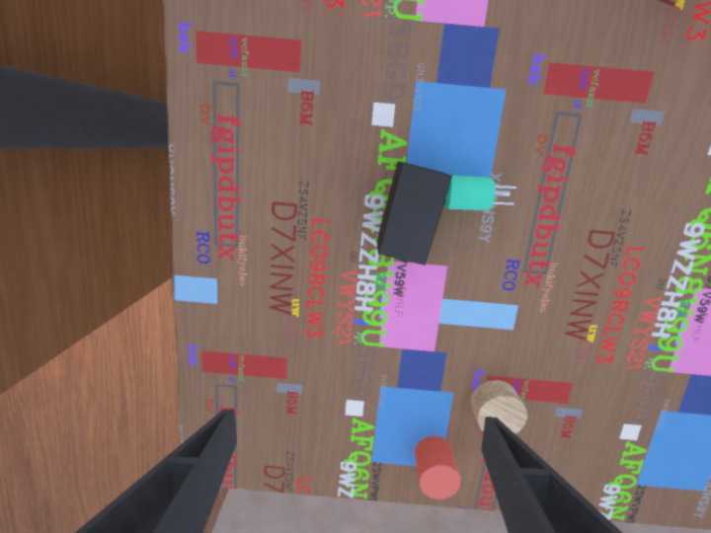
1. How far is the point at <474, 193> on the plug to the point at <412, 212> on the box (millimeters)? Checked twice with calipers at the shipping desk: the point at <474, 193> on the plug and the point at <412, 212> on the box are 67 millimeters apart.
67 millimeters
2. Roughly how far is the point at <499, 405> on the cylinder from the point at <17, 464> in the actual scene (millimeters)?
2067 millimeters
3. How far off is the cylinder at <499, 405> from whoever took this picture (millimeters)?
490 millimeters
